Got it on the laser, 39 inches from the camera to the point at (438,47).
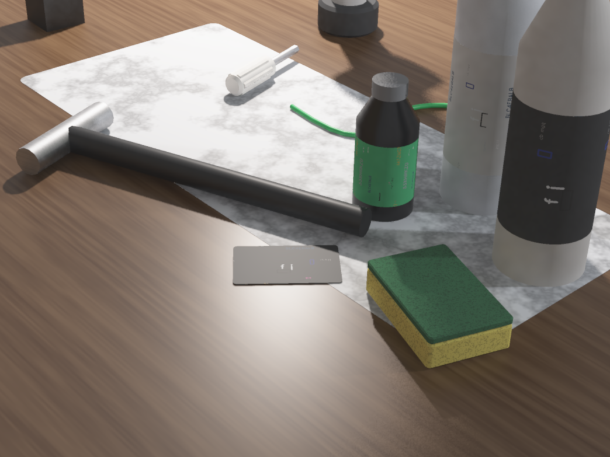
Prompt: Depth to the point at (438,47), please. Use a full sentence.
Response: The range from the camera to the point at (438,47) is 39 inches.

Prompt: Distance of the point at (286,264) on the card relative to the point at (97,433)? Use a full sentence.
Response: The segment joining the point at (286,264) on the card and the point at (97,433) has a length of 7.1 inches.

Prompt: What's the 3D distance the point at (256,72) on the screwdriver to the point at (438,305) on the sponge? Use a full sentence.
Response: Going straight from the point at (256,72) on the screwdriver to the point at (438,305) on the sponge covers 13.7 inches.

